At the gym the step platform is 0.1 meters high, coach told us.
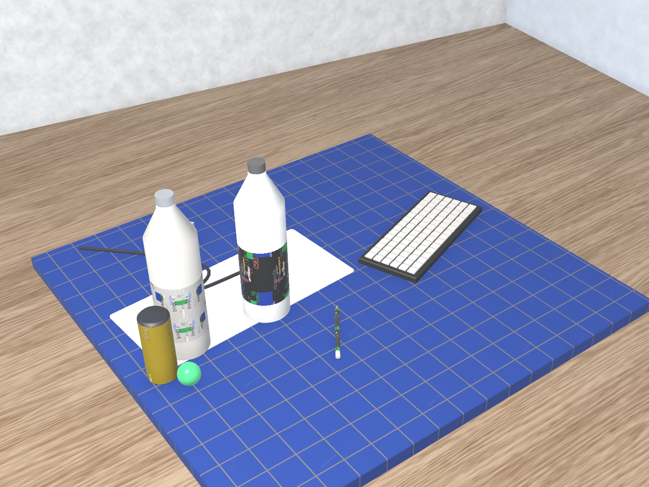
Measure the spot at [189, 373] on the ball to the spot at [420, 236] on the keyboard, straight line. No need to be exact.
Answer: 0.6 meters
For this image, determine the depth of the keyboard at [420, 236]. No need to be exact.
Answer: 1.8 meters
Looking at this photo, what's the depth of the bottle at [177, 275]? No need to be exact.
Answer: 1.4 meters
